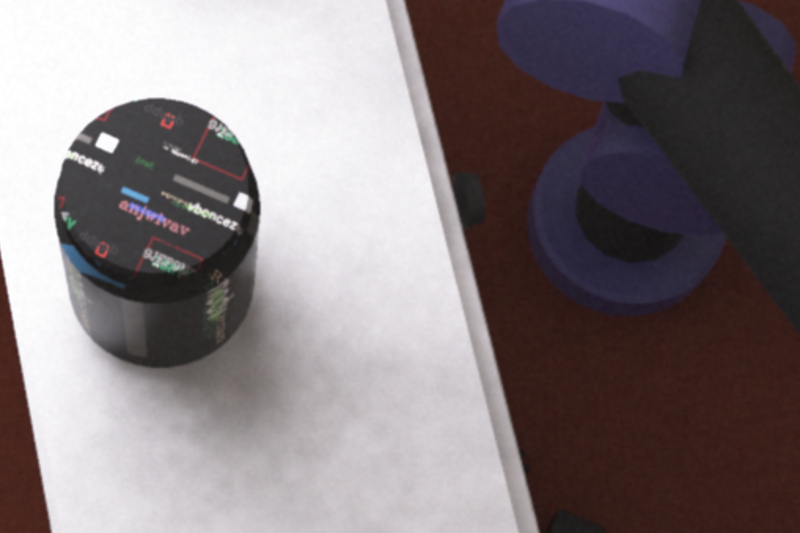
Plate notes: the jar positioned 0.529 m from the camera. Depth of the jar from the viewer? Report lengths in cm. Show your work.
Depth = 52.9 cm (as stated)
There's nothing to calculate: the depth is 52.9 cm.
